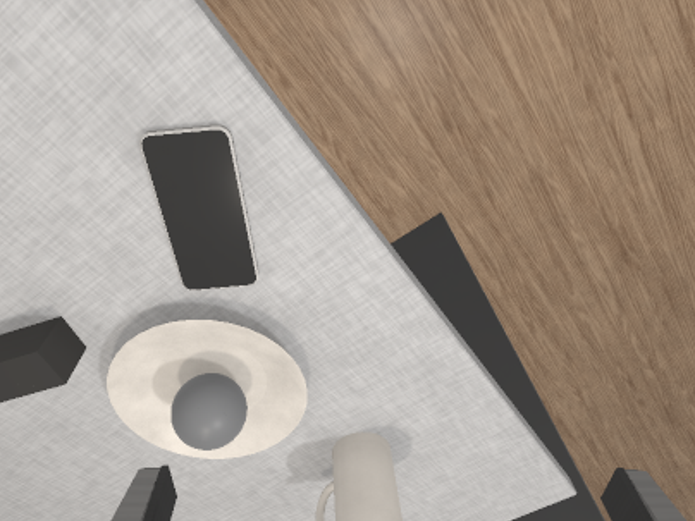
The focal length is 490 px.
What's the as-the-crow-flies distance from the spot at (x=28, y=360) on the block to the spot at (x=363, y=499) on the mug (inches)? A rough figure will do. 14 inches.
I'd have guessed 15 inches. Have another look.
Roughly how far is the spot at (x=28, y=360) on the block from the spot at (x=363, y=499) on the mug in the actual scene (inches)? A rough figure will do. 14 inches.
